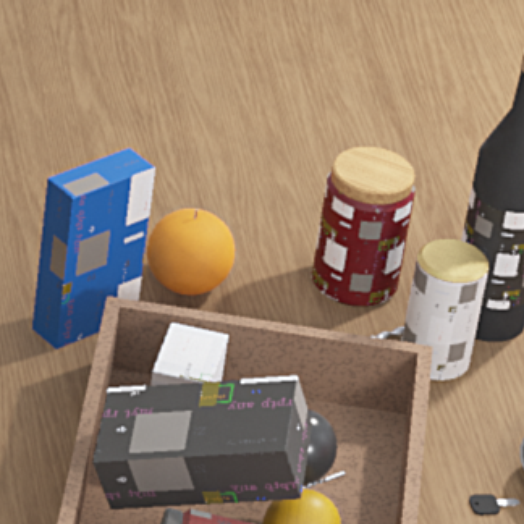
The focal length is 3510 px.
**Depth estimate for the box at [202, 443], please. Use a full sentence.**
In camera coordinates, the box at [202, 443] has a depth of 296 cm.

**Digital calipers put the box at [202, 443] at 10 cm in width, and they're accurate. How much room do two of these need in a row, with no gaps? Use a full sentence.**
Going by the figure you gave, it's 20 cm.

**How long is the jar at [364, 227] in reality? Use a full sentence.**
The overall length of the jar at [364, 227] works out to 15 cm.

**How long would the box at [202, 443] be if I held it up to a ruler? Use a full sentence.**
Along its longest axis, the box at [202, 443] measures 18 cm.

